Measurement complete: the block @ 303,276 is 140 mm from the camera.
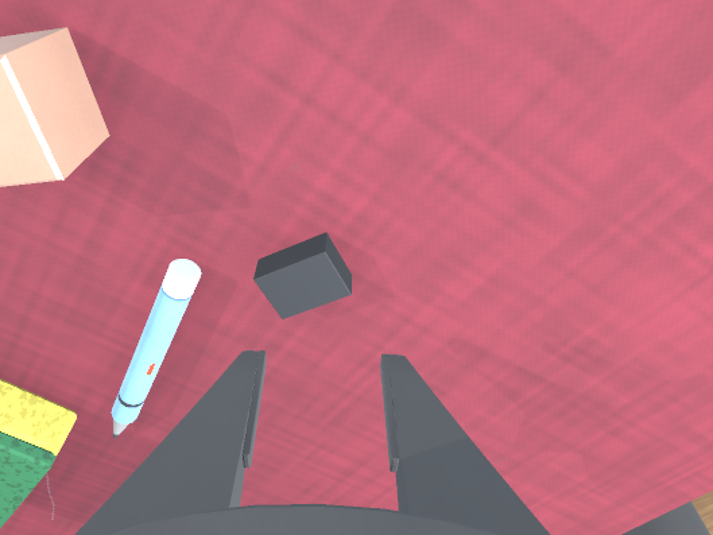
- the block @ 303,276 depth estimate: 140 mm
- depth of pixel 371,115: 122 mm
